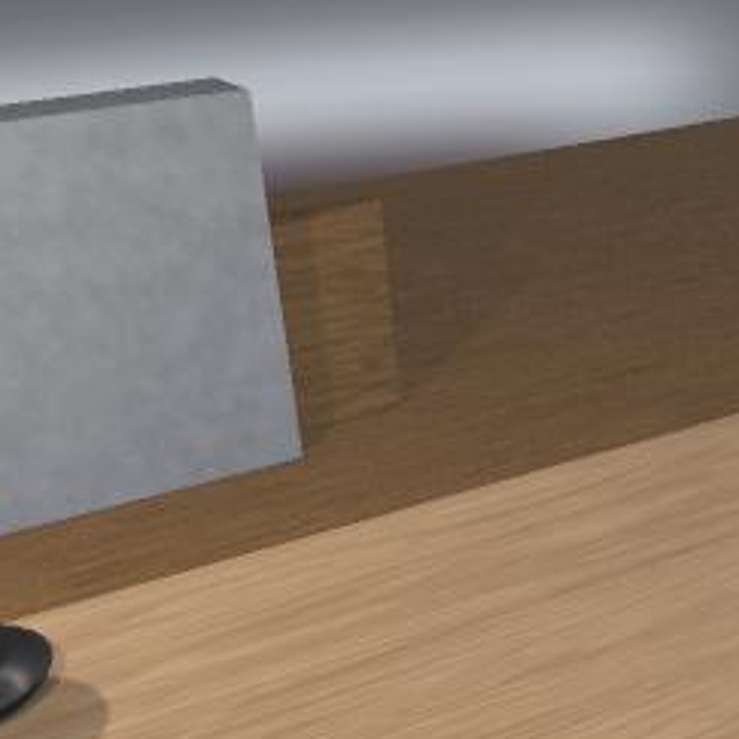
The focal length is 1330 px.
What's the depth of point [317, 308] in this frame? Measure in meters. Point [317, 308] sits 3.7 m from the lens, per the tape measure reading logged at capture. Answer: That's 3.7 m.
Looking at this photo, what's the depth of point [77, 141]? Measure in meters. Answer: Depth: 3.16 m.
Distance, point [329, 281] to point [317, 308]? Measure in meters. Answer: 0.08 m
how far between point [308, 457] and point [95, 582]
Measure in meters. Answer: I get 0.75 m.
